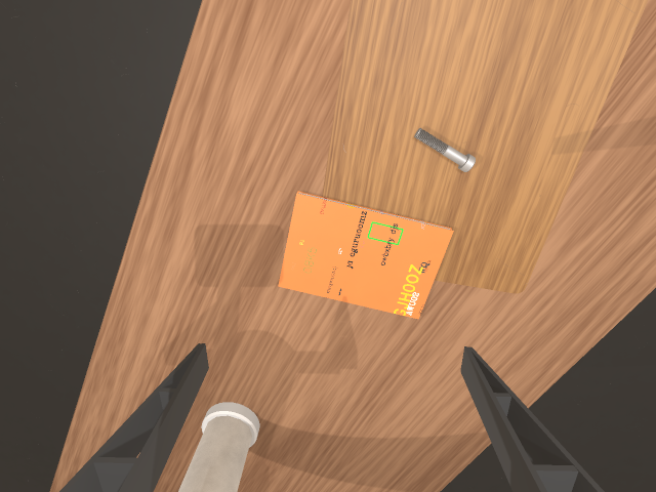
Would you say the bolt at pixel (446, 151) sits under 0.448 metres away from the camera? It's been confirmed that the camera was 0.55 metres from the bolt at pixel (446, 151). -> no
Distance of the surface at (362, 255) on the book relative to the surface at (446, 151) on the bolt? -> 0.21 metres
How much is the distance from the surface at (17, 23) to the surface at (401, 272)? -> 2.041 metres
